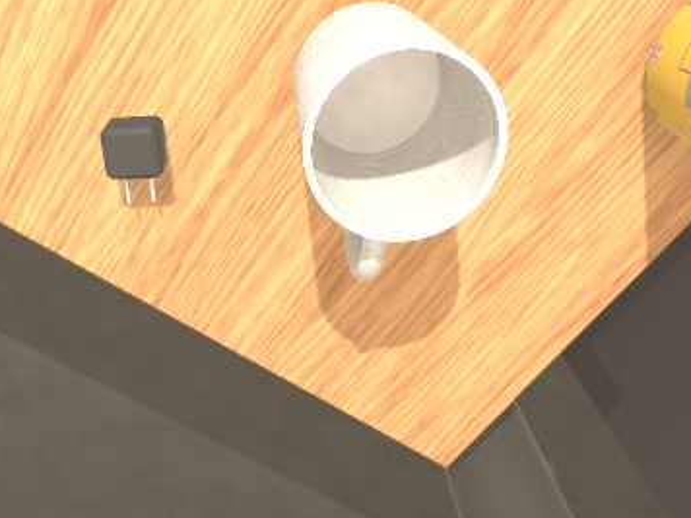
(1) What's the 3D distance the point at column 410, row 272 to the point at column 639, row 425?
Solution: 51.4 cm
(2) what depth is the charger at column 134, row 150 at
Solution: 35.7 cm
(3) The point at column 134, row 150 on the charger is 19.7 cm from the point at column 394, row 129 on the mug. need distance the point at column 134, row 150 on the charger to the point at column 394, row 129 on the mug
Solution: 19.7 cm
